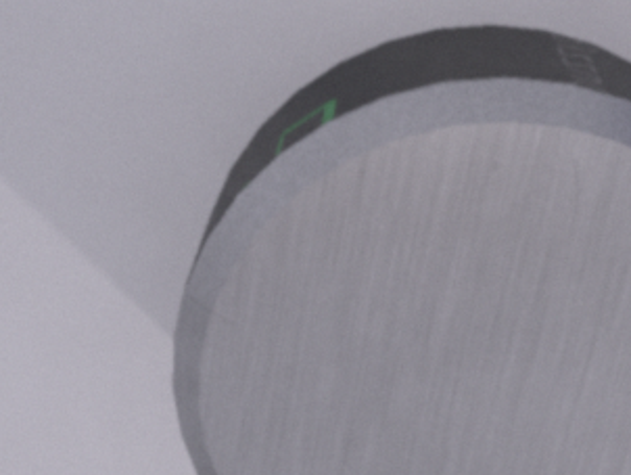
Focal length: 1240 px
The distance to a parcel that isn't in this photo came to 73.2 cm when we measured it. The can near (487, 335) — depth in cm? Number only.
15.6
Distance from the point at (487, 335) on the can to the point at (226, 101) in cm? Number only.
5.4
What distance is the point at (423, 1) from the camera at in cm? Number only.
17.4
